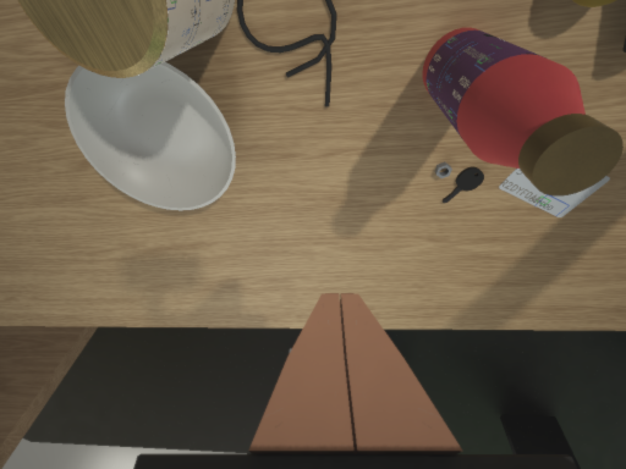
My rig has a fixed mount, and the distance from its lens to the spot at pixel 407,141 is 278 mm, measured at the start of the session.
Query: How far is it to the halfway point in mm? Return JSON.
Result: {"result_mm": 139}
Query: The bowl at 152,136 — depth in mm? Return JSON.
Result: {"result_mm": 287}
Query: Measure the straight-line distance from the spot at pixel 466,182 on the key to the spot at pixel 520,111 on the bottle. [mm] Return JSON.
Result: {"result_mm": 176}
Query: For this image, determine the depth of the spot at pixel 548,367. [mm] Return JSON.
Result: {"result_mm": 2026}
